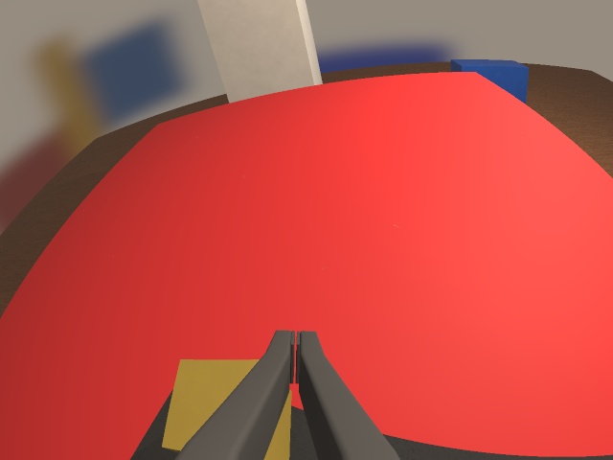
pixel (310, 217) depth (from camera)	34.1 centimeters
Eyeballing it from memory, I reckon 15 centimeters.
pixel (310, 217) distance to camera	34.1 centimeters
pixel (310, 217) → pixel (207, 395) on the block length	22.9 centimeters
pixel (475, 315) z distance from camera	20.9 centimeters
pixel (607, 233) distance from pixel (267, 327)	37.2 centimeters
